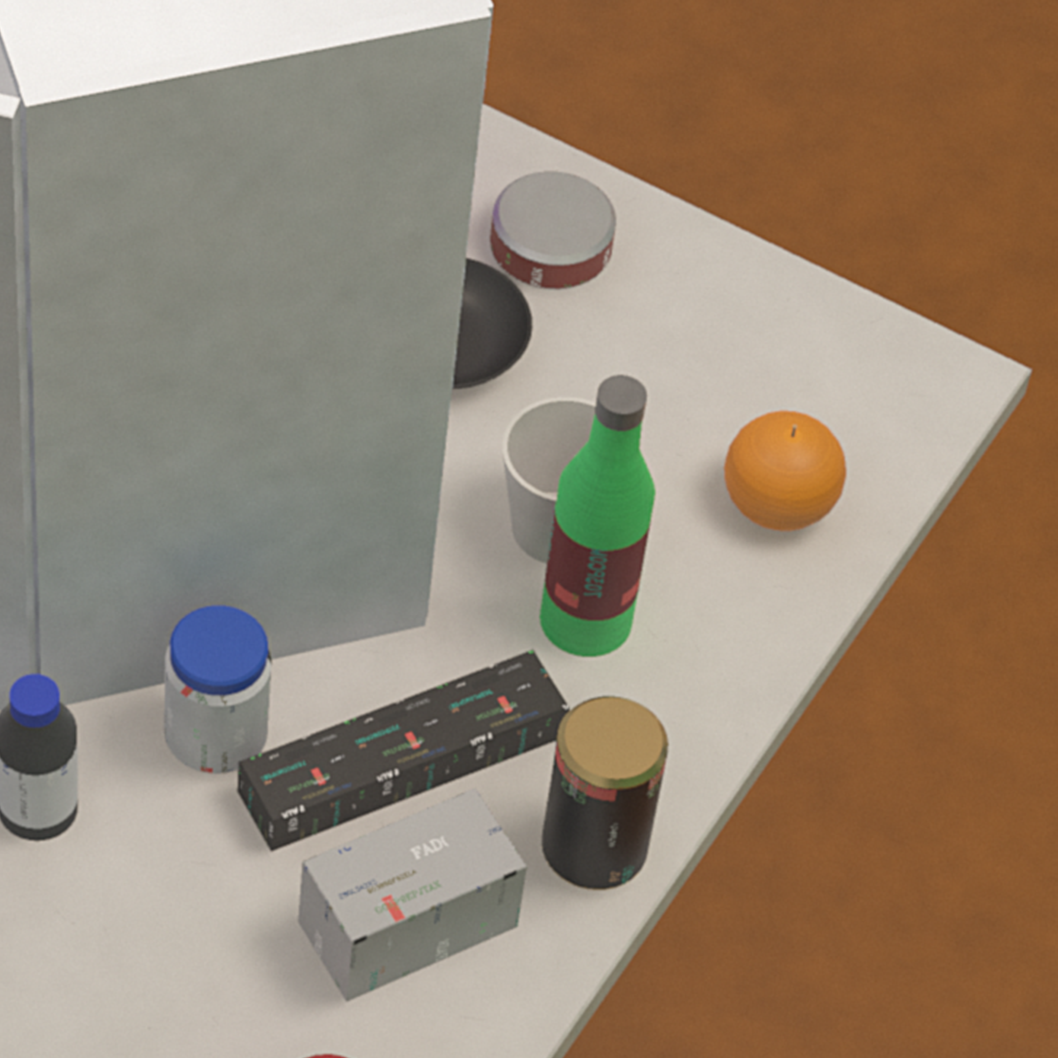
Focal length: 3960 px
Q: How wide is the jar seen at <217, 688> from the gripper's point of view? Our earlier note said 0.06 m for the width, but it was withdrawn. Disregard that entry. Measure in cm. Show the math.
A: Distance from the camera ≈ 241.8 cm
Edges: (165, 689), (268, 689)
Span in pixels = 268 − 165 = 103 px
Real span = distance from the camera × span in pixels ÷ focal length = 241.8 × 103 ÷ 3960 = 6.3 cm
